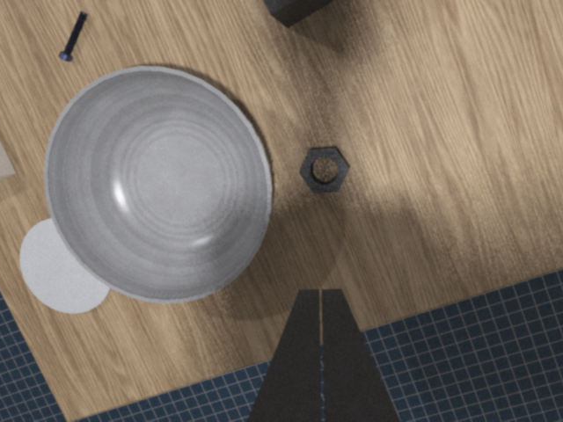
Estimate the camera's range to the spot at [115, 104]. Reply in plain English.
About 378 mm from the camera.
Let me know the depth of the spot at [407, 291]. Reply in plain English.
About 389 mm from the camera.
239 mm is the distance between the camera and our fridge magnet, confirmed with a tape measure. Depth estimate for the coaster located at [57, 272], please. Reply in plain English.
Depth: 441 mm.
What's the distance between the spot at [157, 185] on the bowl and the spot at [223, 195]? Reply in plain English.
The distance is about 54 mm.
